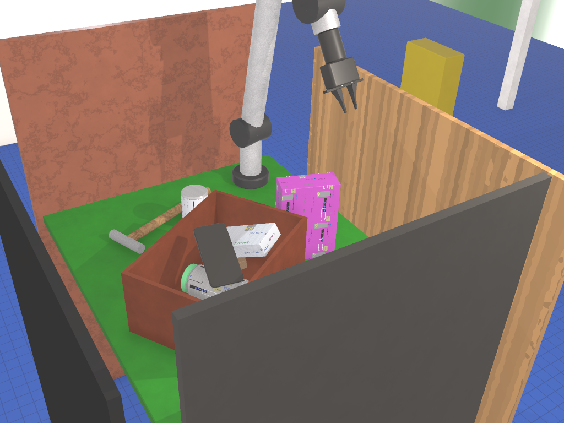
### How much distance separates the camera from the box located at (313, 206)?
156 centimeters

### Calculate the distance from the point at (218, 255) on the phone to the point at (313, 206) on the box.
28.7 centimeters

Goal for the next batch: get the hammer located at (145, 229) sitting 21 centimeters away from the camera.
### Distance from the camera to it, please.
170.3 centimeters

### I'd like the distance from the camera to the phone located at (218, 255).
141.9 centimeters

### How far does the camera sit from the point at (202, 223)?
157.1 centimeters

